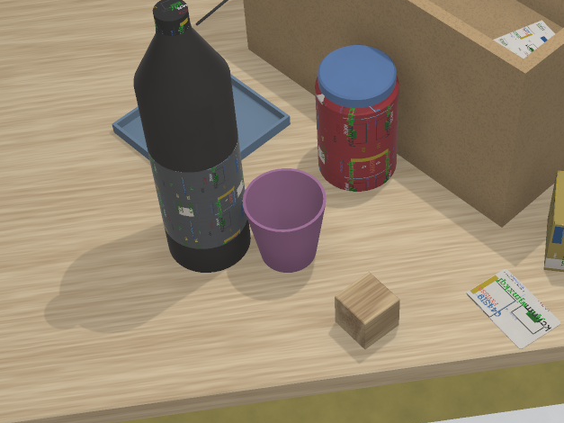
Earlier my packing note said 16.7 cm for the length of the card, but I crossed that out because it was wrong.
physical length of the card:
8.2 cm.
